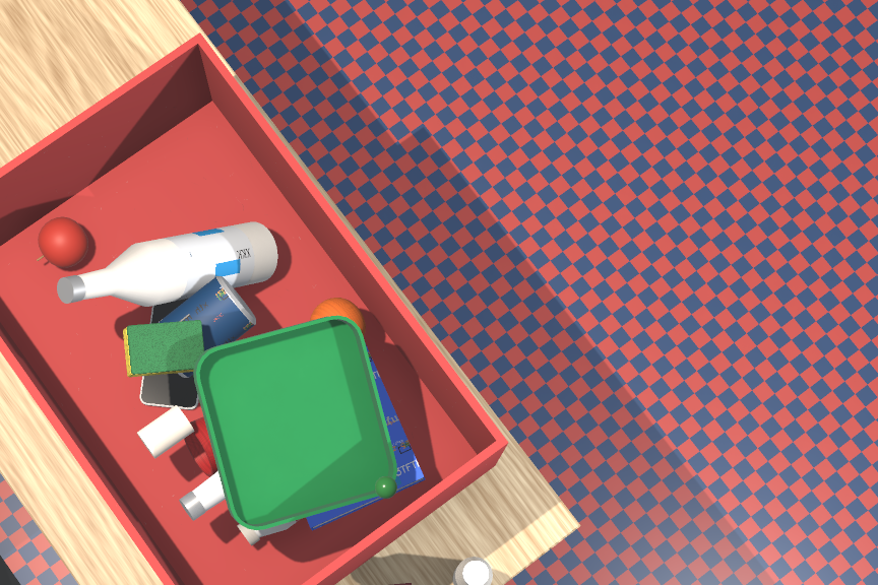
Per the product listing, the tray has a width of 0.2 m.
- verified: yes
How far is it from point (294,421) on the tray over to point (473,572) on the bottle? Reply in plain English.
The Euclidean distance from point (294,421) on the tray to point (473,572) on the bottle measures 0.27 m.
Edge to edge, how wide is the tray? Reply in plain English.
The span of the tray from edge to edge is 0.2 m.
